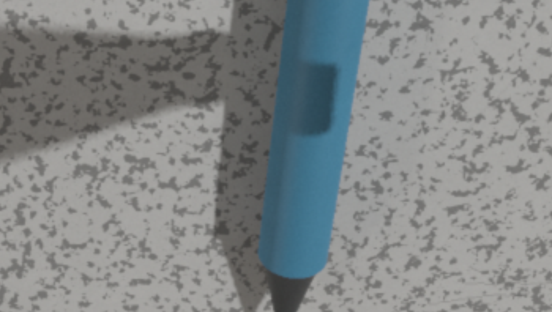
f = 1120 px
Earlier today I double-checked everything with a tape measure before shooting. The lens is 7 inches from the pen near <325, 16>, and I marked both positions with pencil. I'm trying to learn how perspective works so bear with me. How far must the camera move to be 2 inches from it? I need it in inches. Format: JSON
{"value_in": 5}
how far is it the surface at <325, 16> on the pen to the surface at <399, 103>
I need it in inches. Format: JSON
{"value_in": 1.3}
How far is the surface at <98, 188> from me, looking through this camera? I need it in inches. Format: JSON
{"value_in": 8.3}
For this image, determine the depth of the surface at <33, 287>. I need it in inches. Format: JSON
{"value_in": 8.8}
